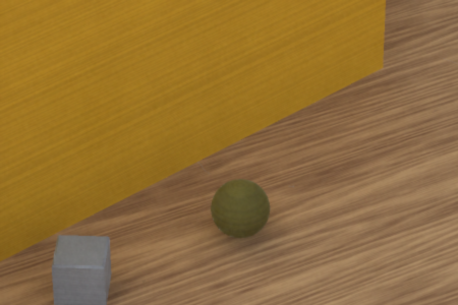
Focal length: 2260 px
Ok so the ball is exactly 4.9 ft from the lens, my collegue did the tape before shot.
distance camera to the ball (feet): 4.9
